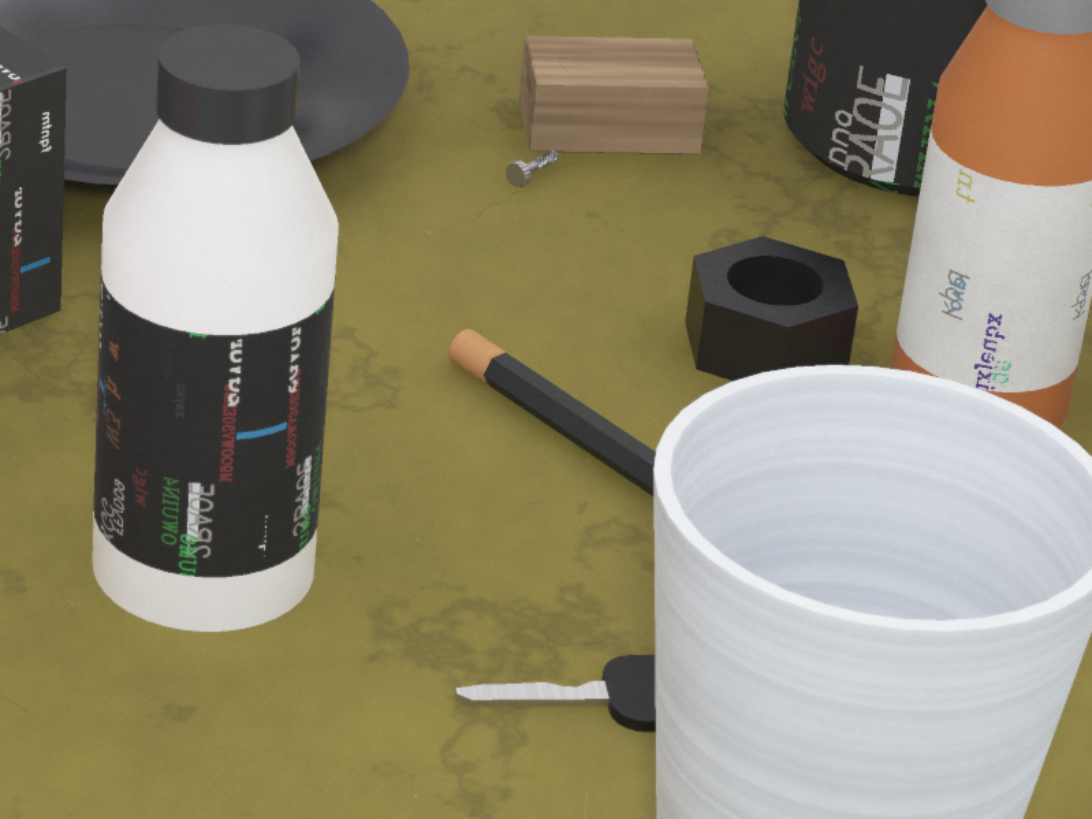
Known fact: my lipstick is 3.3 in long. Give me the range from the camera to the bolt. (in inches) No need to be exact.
38 in
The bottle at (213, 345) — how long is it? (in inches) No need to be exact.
5 in
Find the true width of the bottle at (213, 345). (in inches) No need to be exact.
2 in
